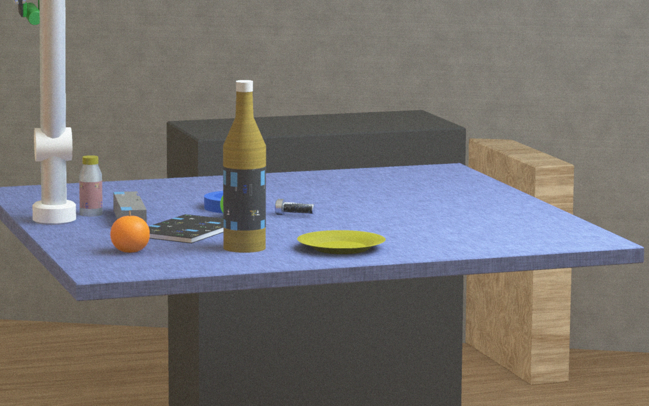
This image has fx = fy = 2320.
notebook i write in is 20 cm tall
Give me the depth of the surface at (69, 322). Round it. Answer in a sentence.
It's 751 cm away.
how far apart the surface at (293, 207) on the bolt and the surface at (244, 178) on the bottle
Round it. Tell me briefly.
36 cm or so.
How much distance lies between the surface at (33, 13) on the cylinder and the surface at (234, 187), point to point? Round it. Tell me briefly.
Close to 92 cm.
